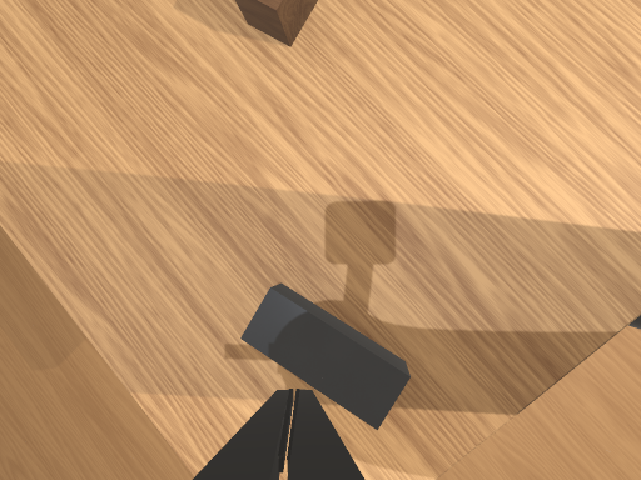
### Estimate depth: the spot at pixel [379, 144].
Estimated at 8 in.

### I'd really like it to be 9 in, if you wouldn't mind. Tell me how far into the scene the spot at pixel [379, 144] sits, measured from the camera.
The depth is 8 in.

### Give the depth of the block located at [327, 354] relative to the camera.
The camera is 7 in from the block located at [327, 354].

